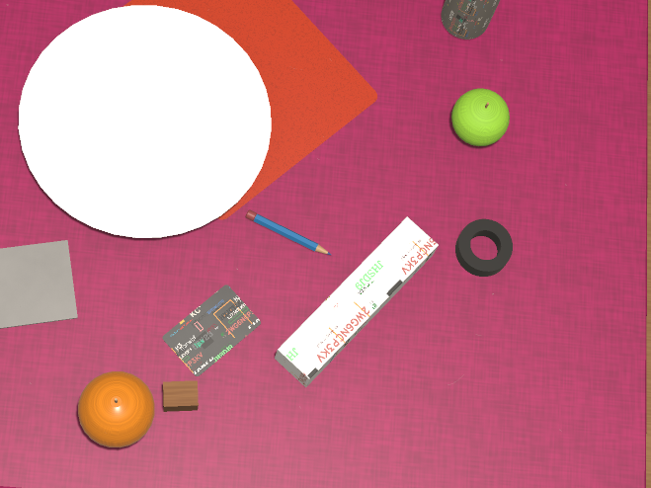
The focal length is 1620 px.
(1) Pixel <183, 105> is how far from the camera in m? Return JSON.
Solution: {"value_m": 1.69}
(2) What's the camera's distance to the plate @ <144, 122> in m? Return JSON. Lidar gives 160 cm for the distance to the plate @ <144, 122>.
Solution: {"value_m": 1.6}
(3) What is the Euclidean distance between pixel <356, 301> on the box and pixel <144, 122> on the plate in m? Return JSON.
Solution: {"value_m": 0.28}
